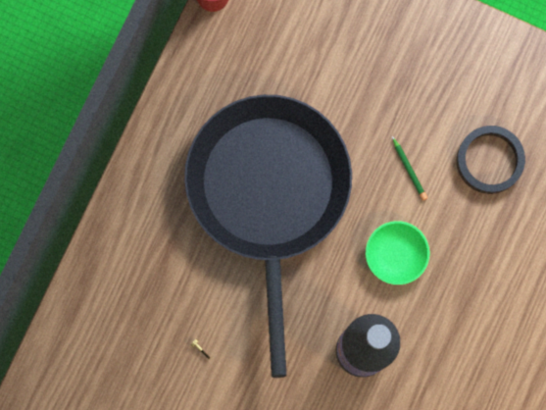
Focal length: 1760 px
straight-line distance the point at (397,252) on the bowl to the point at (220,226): 0.8 ft
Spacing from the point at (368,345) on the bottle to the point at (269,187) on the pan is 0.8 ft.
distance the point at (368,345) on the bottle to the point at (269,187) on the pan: 0.8 ft
